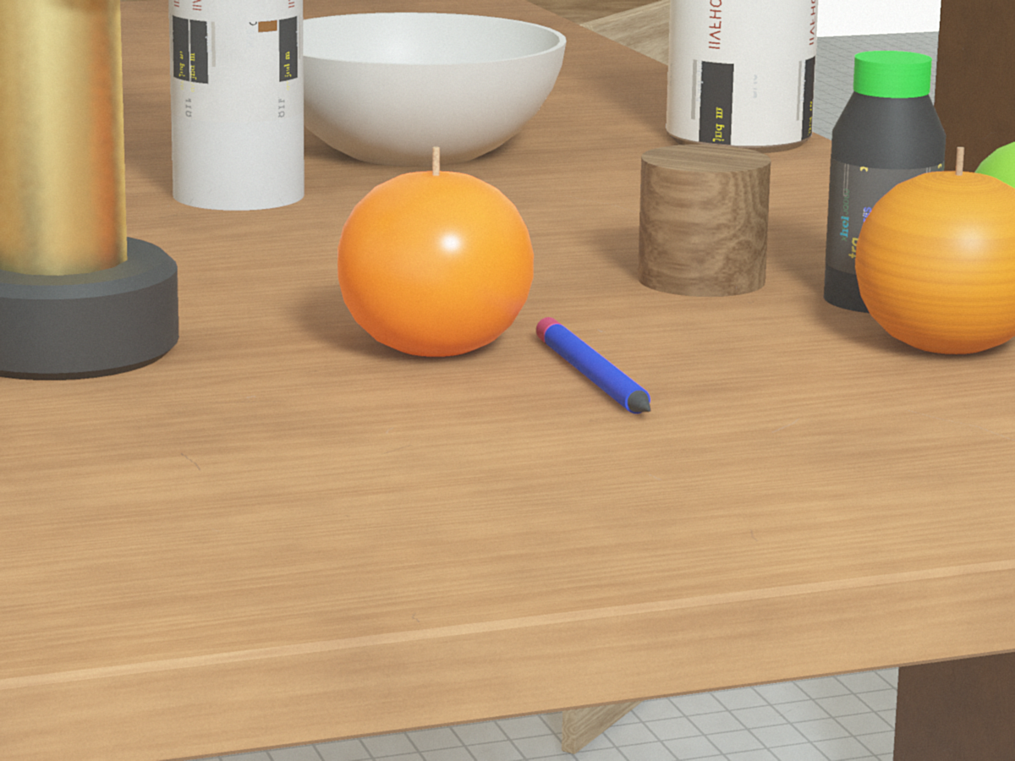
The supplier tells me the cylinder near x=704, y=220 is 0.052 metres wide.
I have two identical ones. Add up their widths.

0.104 metres

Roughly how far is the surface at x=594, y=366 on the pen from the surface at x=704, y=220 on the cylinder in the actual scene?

0.136 metres

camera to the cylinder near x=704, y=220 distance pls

1.07 metres

